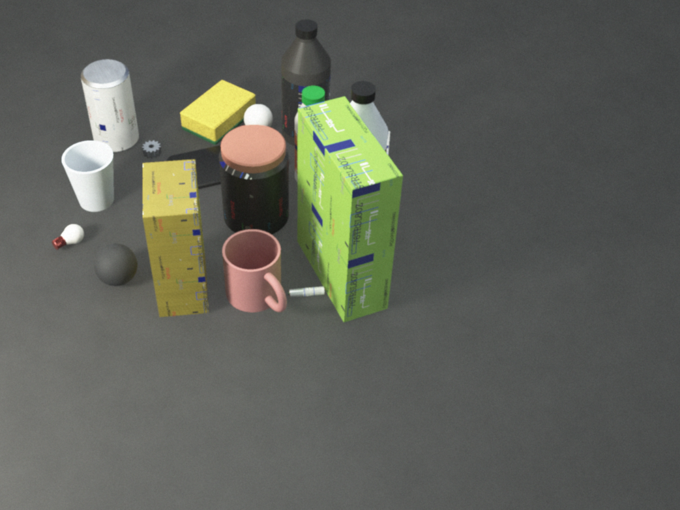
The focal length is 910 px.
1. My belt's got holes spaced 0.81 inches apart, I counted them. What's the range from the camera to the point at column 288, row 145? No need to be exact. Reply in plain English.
The point at column 288, row 145 sits 53 inches from the camera.
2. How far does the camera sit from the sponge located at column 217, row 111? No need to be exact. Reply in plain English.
The range from the camera to the sponge located at column 217, row 111 is 53 inches.
